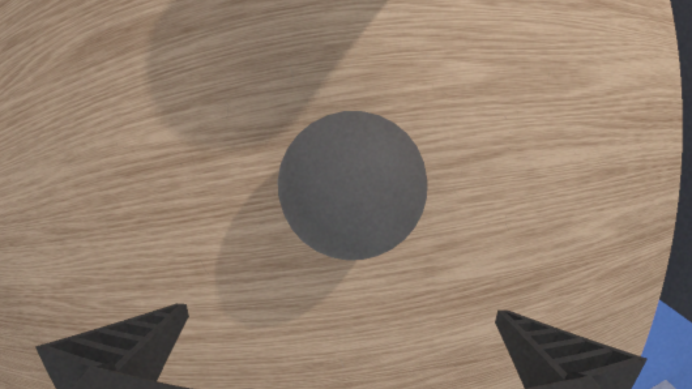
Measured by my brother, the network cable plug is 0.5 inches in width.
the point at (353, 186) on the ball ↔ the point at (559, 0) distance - 7.2 inches.
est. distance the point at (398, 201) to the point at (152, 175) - 5.8 inches.
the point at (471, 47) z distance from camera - 6.9 inches.
